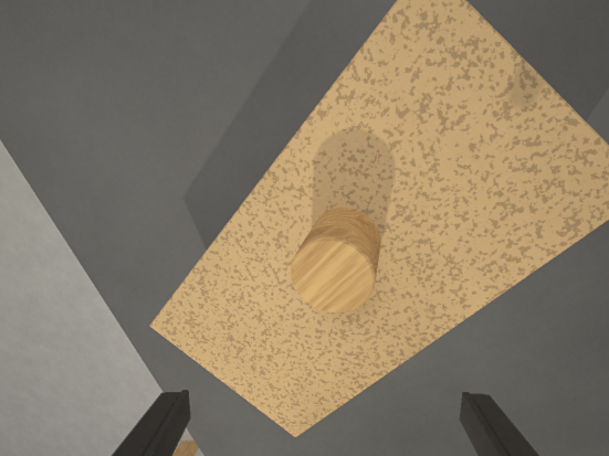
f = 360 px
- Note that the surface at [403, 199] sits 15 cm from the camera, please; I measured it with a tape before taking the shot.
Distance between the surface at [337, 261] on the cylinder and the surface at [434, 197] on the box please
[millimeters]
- 52 mm
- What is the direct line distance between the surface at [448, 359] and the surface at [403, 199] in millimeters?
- 177 mm
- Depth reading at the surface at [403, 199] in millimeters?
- 150 mm
